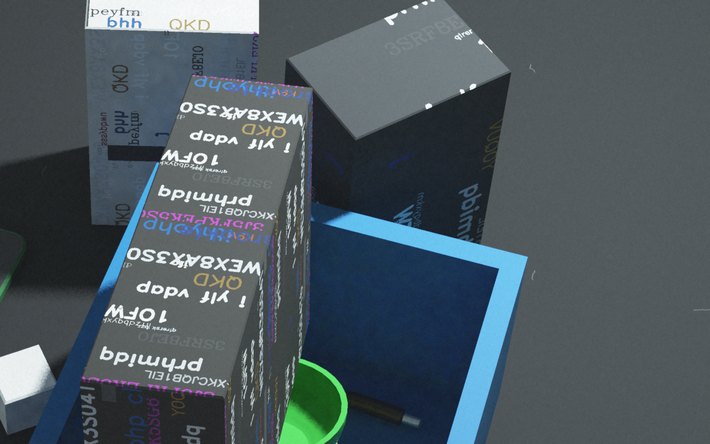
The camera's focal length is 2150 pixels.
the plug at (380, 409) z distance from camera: 116 centimeters
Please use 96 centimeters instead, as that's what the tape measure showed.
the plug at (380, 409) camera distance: 96 centimeters
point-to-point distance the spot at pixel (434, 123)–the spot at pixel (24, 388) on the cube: 21 centimeters
